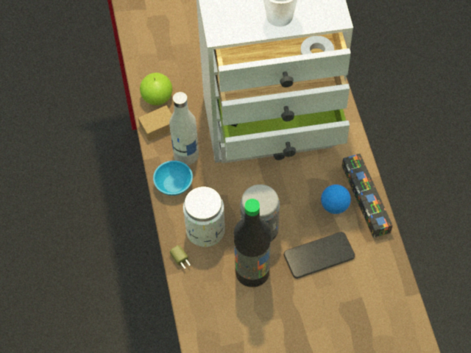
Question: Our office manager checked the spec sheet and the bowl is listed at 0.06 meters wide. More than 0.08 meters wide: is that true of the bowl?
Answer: no

